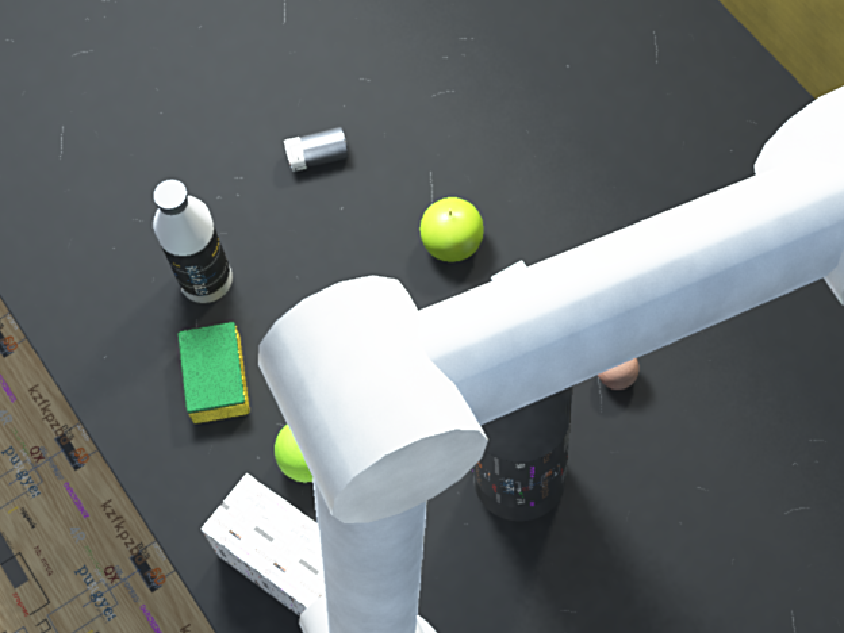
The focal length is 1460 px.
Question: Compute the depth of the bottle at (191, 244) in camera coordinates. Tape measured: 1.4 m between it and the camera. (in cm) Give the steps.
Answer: Distance from the camera = 140.0 cm (your figure)
No estimate is needed, so the answer is 140.0 cm.
